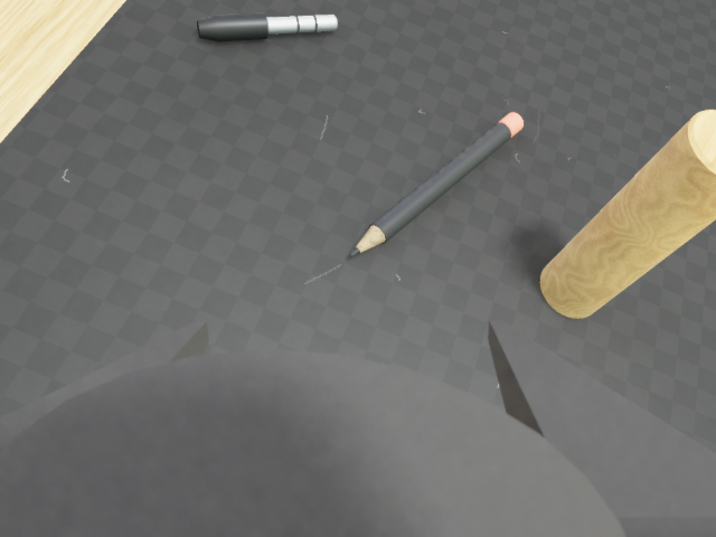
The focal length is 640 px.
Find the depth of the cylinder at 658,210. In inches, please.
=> 6.8
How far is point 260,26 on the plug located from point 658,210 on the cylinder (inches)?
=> 6.5
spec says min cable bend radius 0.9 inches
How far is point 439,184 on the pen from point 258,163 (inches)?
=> 2.6
